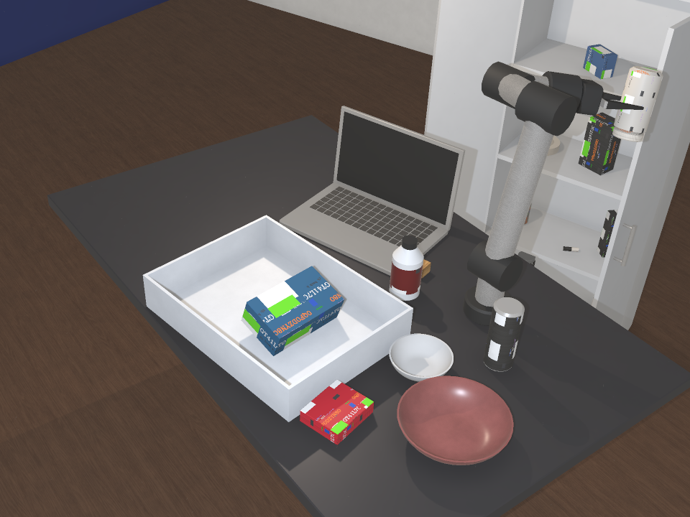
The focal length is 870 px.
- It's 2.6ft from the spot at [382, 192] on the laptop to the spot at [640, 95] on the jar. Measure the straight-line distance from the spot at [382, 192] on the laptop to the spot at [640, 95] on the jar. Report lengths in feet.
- 2.6ft
